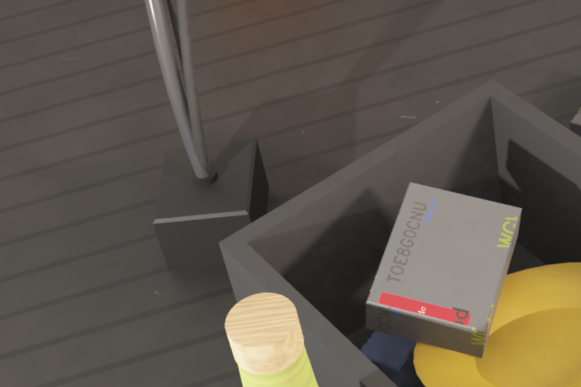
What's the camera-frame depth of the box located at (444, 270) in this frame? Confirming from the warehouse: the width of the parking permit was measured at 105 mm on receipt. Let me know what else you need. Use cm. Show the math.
Real size ≈ 6.6 cm
Edge pixels: (385, 251), (502, 285)
Size in pixels = √((502 − 385)² + (285 − 251)²) = 122 px
Focal length ≈ 1380 px
Distance from the camera = focal length × real size ÷ size in pixels = 1380 × 6.6 ÷ 122 = 74.7 cm
